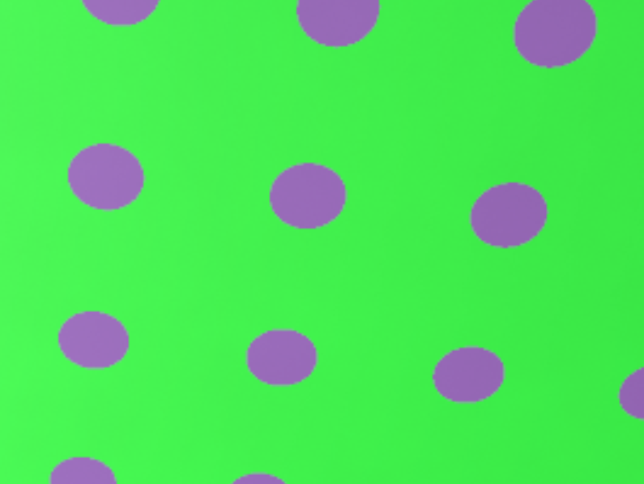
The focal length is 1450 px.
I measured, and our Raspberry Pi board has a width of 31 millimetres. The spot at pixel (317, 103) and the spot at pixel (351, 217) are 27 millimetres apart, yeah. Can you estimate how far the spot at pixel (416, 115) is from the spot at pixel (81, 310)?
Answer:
82 millimetres
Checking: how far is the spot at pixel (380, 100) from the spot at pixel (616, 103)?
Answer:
45 millimetres
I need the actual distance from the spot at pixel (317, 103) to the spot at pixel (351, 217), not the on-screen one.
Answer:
27 millimetres
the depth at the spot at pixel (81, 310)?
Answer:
305 millimetres
